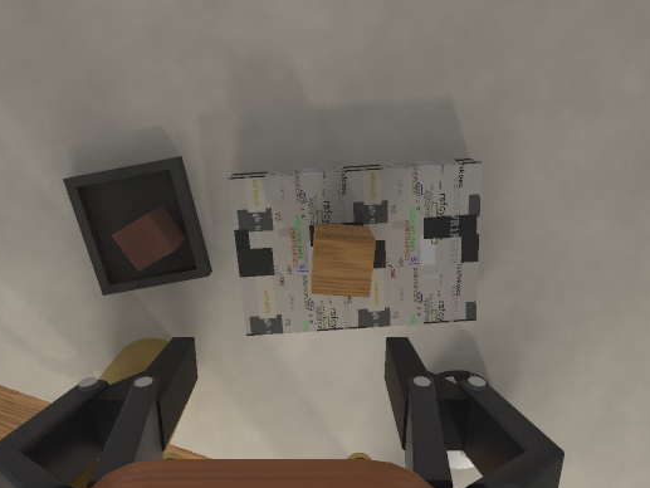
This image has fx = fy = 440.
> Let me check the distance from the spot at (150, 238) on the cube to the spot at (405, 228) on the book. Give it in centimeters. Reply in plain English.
A straight line from the spot at (150, 238) on the cube to the spot at (405, 228) on the book would be 19.4 centimeters long.
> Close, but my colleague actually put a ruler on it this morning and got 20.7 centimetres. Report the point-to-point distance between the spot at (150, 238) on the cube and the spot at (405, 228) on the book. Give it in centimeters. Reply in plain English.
The segment joining the spot at (150, 238) on the cube and the spot at (405, 228) on the book has a length of 20.7 centimeters.
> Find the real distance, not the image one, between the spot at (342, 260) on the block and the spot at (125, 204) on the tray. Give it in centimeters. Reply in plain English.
In the real scene, the spot at (342, 260) on the block and the spot at (125, 204) on the tray are separated by 19.8 centimeters, point to point.
